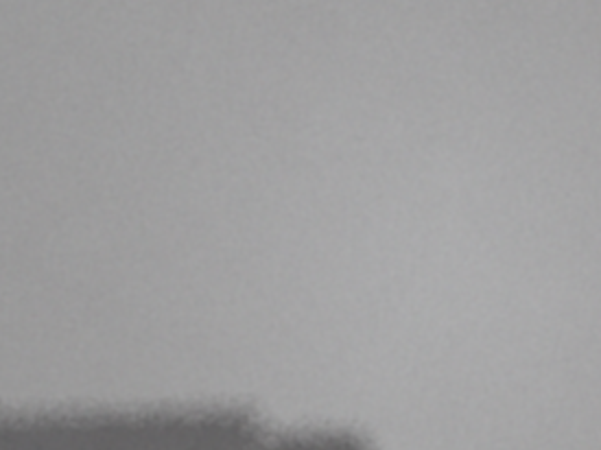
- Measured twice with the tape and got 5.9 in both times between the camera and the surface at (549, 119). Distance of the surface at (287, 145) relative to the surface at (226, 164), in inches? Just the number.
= 0.3
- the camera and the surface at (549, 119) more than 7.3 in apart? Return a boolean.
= false
